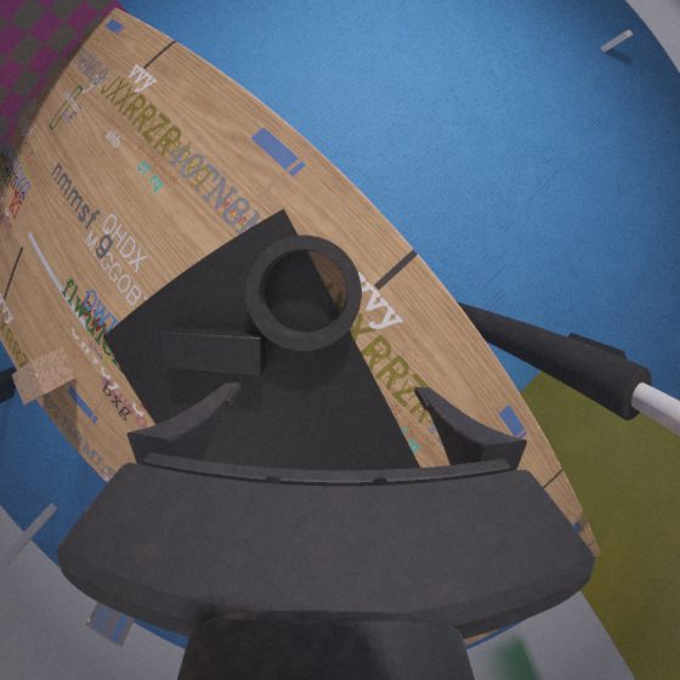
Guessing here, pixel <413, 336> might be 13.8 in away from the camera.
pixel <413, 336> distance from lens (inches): 11.3
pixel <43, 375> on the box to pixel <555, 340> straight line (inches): 32.7
